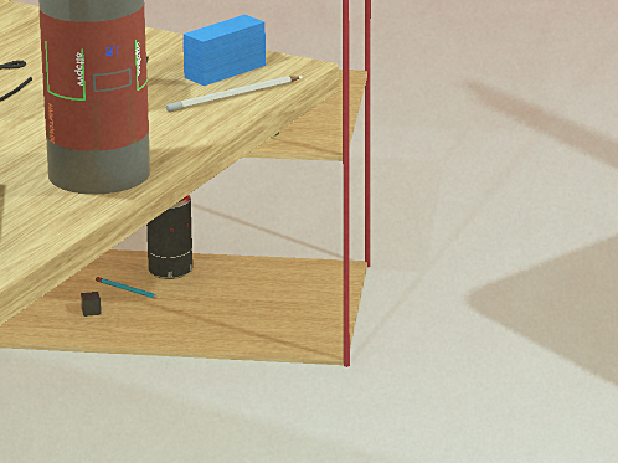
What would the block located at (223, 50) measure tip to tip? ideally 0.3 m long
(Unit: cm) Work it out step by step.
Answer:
Depth ≈ 221.8 cm
Endpoints: (184, 62), (264, 36)
Apparent size = √((264 - 184)² + (62 - 36)²) = 84 px
Focal length ≈ 2340 px
True size = depth × apparent size / focal length = 221.8 × 84 / 2340 = 8.0 cm
